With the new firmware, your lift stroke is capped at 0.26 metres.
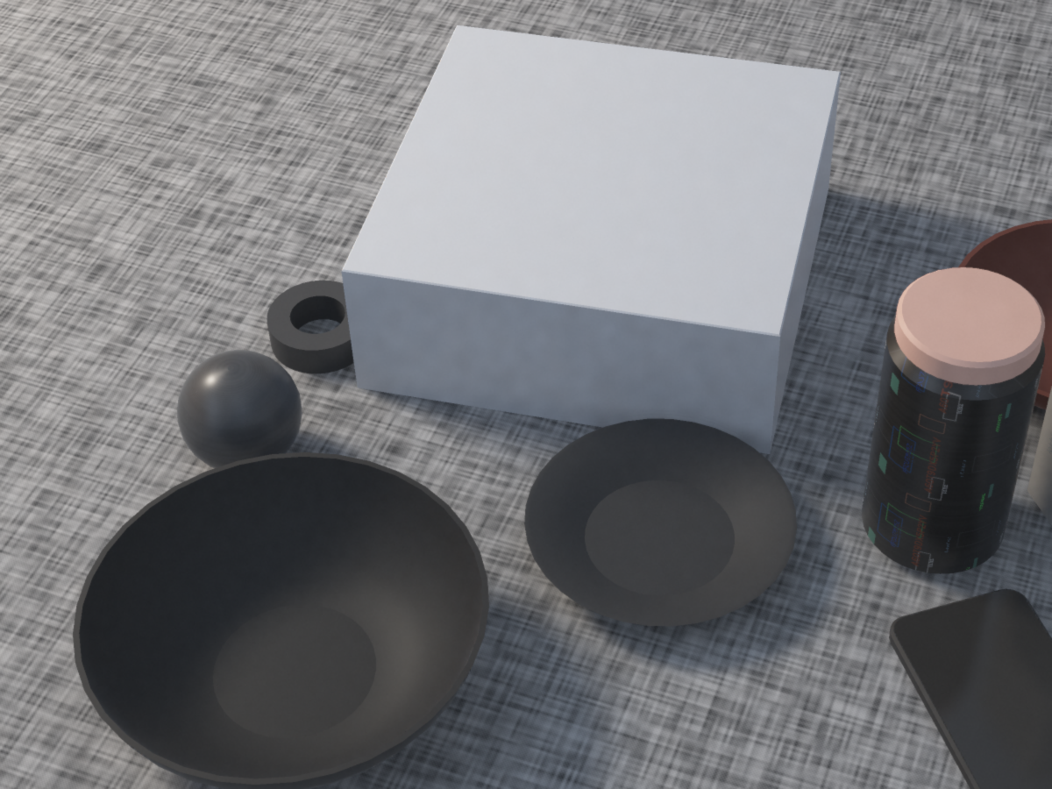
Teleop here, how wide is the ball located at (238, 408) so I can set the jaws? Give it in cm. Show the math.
Distance ≈ 101.4 cm
Edges: (177, 418), (298, 392)
Apparent size = √((298 - 177)² + (418 - 392)²) = 124 px
Focal length ≈ 1910 px
Physical size = distance × apparent size / focal length = 101.4 × 124 / 1910 = 6.6 cm
